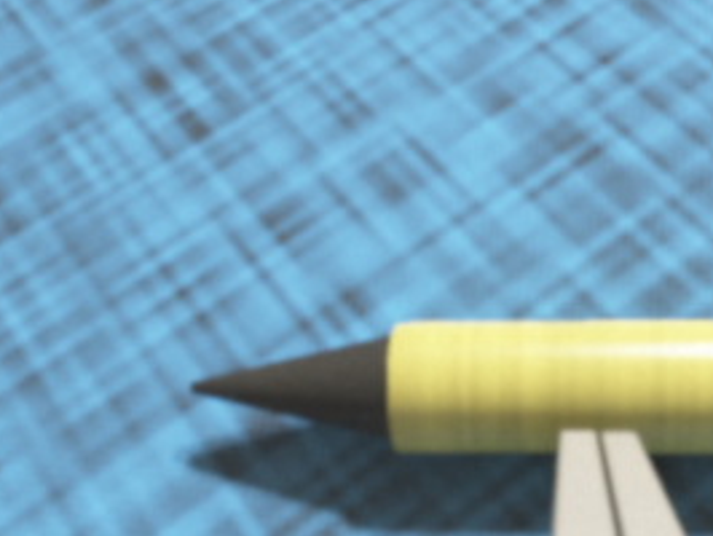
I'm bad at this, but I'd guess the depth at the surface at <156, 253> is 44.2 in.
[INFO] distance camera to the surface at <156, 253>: 6.4 in
